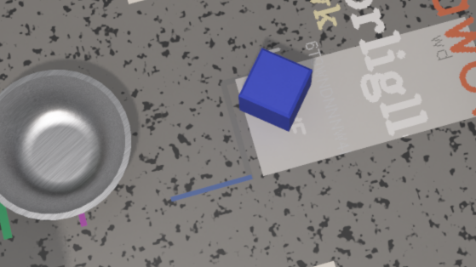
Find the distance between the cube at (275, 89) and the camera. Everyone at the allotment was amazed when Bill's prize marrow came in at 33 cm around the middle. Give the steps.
Real size ≈ 3.2 cm
Endpoints: (248, 76), (302, 102)
Size in pixels = √((302 − 248)² + (102 − 76)²) = 60 px
Focal length ≈ 1210 px
Depth = focal length × real size / size in pixels = 1210 × 3.2 / 60 = 64.5 cm
